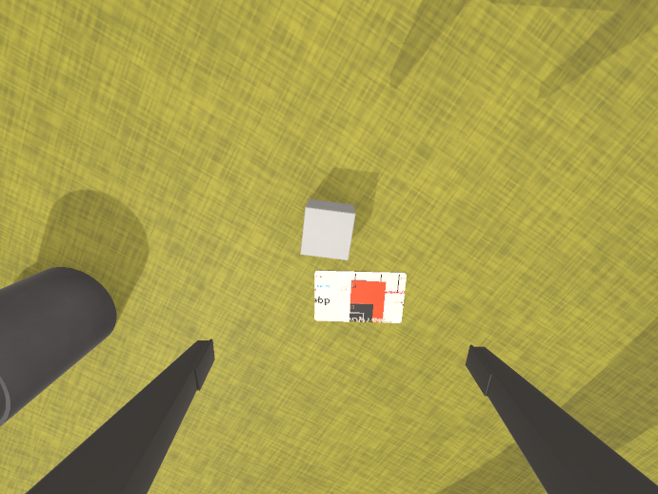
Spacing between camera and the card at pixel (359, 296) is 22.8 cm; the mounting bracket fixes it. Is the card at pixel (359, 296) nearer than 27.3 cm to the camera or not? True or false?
True
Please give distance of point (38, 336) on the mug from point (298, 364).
About 17 cm
